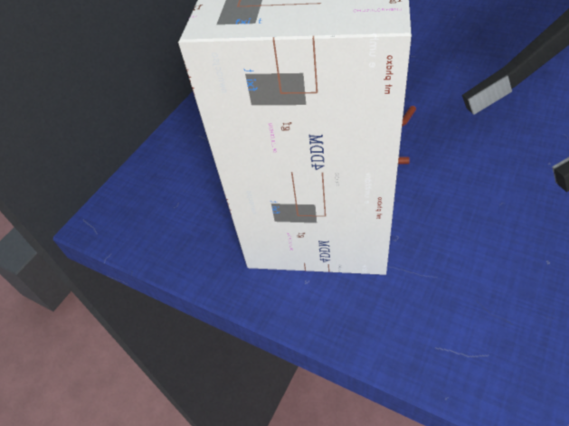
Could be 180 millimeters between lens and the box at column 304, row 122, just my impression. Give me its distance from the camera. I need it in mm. 235 millimeters.
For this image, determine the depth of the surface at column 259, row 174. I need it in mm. 268 millimeters.
